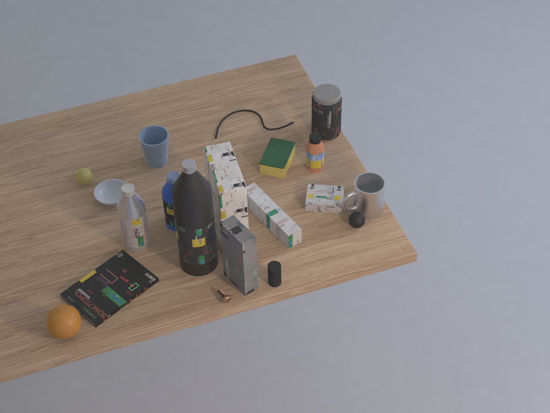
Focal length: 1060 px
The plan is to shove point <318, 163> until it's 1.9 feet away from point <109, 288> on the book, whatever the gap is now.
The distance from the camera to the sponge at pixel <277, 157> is 8.6 feet.
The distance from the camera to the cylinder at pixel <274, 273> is 7.7 feet.
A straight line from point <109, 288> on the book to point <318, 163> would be 2 feet long.
